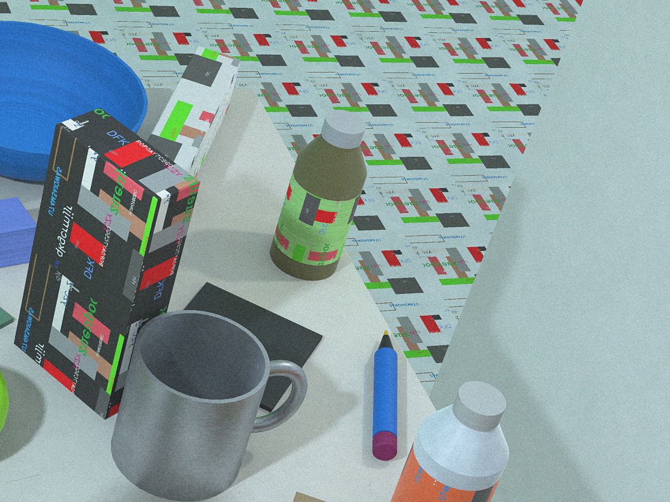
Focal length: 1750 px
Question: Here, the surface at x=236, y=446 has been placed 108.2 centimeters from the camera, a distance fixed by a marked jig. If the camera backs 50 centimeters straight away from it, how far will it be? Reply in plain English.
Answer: That would be 158.2 centimeters.

